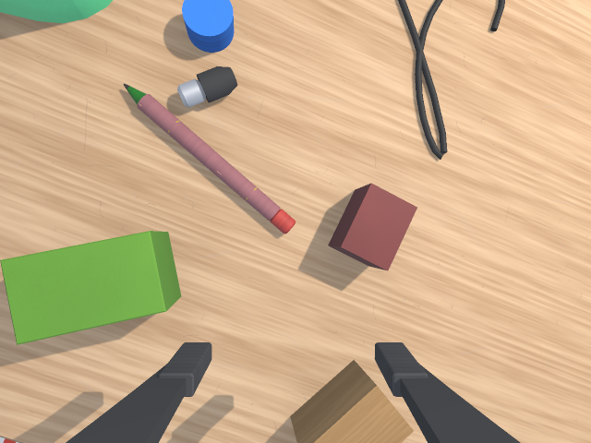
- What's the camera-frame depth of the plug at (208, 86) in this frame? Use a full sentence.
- The camera sees the plug at (208, 86) at a depth of 23.2 cm.
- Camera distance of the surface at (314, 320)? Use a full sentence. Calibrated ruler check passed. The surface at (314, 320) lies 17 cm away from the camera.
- The range from the camera to the surface at (314, 320) is 17 cm.
